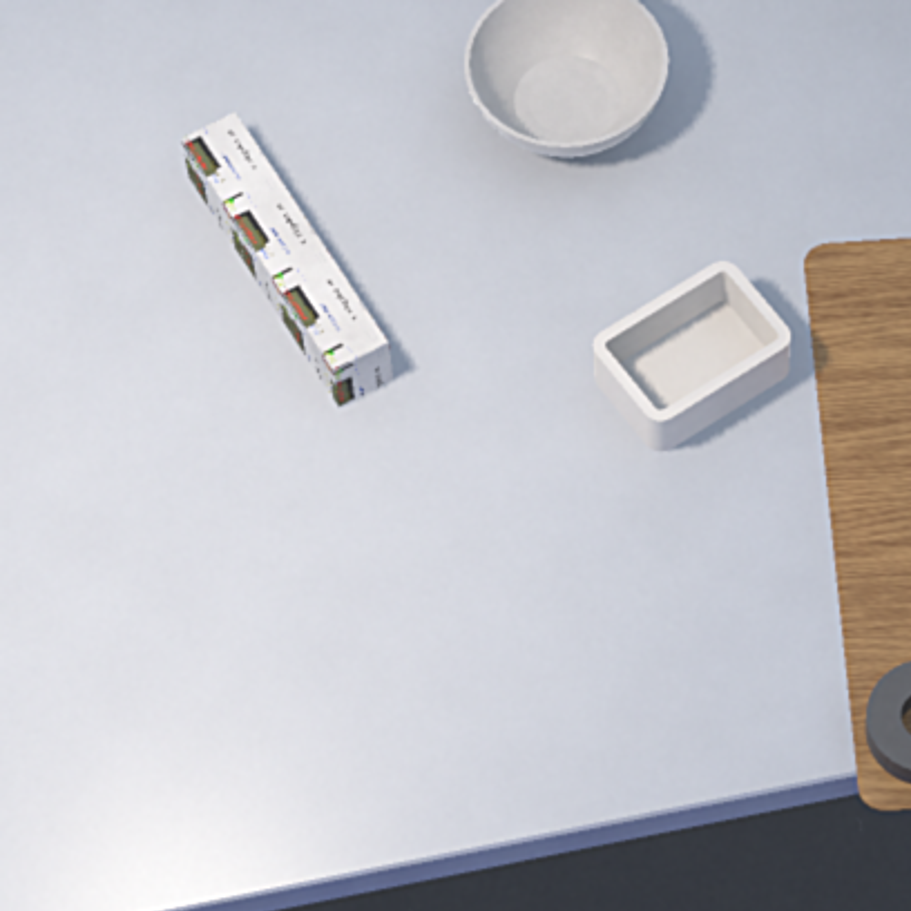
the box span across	0.04 m.
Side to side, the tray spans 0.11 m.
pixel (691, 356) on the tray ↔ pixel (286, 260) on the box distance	0.25 m.
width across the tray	0.11 m.
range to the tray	2.67 m.
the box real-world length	0.2 m.
